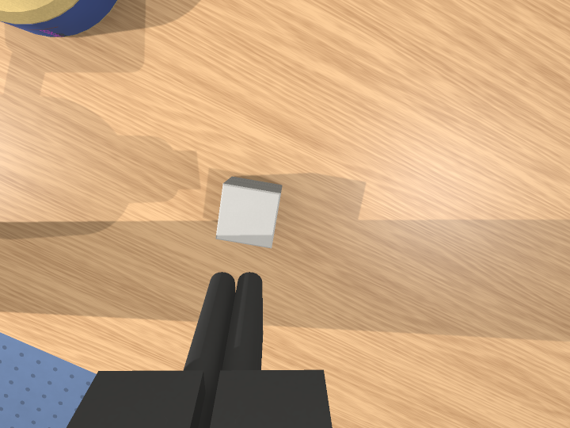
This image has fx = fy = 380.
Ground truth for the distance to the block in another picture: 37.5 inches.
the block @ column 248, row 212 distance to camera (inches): 7.7
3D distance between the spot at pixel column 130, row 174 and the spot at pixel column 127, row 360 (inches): 4.9
